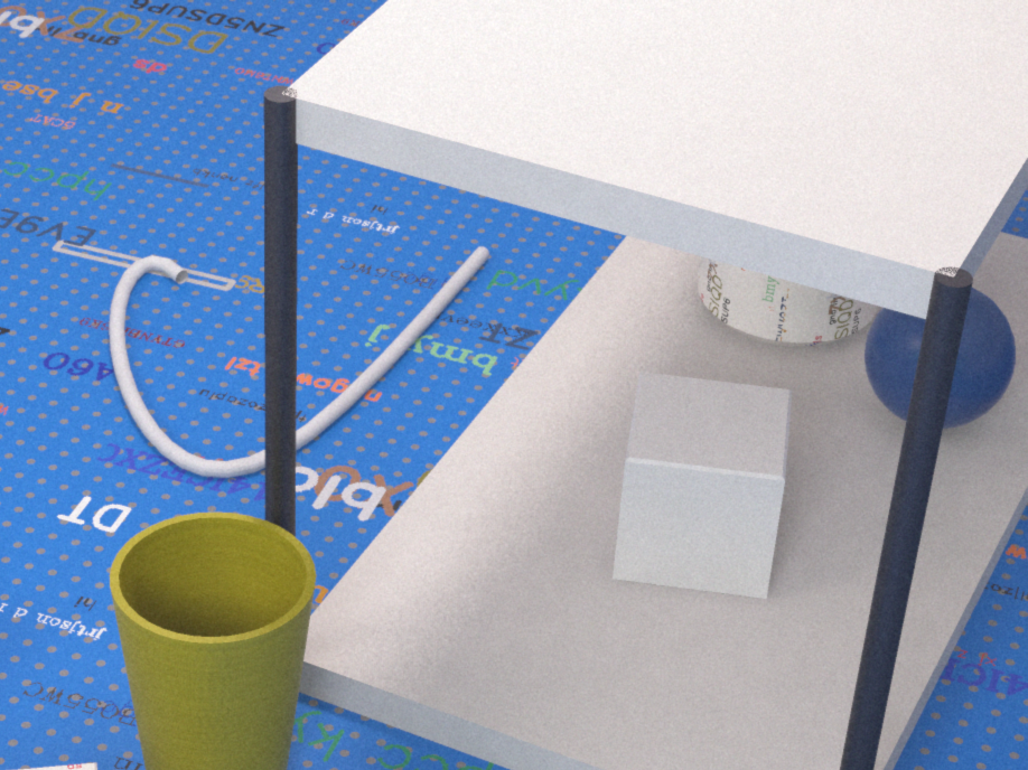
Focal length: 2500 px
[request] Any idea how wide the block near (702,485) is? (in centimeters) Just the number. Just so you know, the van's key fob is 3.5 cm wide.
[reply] 5.7
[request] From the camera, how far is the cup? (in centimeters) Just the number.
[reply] 79.6
